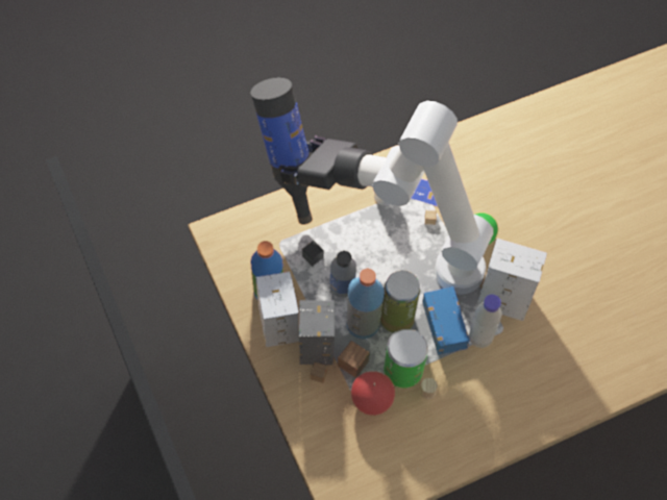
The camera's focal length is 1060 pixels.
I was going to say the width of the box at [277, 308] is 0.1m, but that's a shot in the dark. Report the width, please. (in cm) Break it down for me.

Depth ≈ 190.7 cm
Edges: (259, 312), (296, 306)
Span in the image = √((296 - 259)² + (312 - 306)²) = 37 px
Actual span = depth × span in the image / focal length = 190.7 × 37 / 1060 = 6.7 cm
